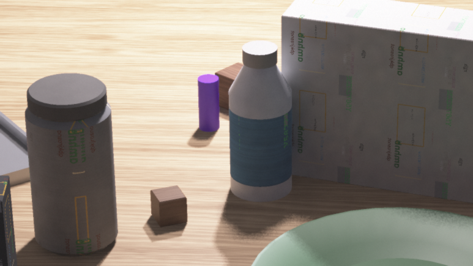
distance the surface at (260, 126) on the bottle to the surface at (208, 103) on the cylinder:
0.15 meters
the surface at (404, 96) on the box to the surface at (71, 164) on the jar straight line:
0.3 meters
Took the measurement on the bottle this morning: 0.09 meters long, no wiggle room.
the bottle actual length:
0.09 meters
